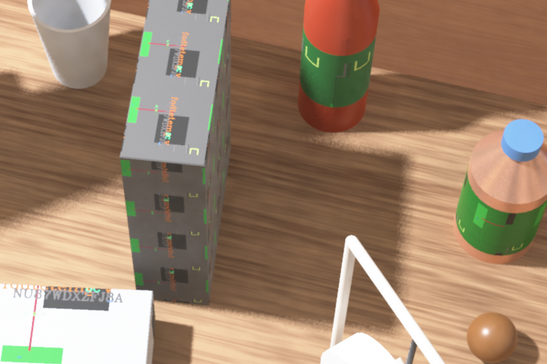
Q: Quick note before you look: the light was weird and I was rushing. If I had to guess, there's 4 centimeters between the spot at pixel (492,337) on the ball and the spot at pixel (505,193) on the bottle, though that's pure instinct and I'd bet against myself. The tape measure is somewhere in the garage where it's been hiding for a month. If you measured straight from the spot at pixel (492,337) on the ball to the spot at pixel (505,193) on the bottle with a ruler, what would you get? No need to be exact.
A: about 11 centimeters
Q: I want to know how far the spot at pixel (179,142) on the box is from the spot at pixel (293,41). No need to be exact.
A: about 69 centimeters
